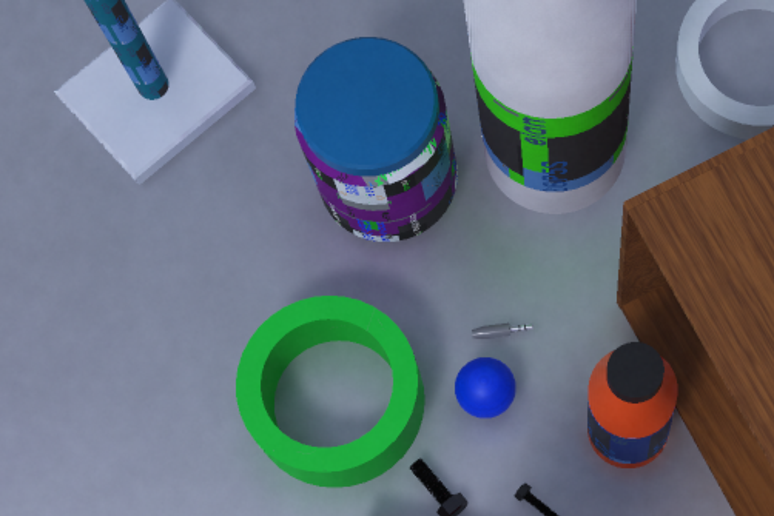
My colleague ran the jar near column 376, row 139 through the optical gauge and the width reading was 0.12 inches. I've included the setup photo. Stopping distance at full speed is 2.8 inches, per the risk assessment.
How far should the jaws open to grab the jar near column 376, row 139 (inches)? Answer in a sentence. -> That 0.12 inches doesn't fit this picture. I'd estimate 3.2 inches.
